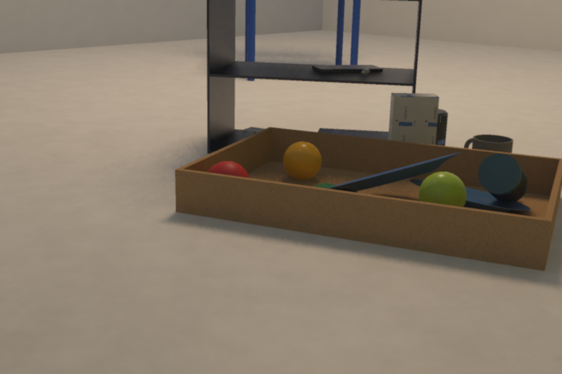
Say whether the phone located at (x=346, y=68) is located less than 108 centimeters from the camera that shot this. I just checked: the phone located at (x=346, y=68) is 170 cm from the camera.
Nope.

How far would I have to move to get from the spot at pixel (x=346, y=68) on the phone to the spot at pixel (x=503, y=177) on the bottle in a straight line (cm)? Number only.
57.4

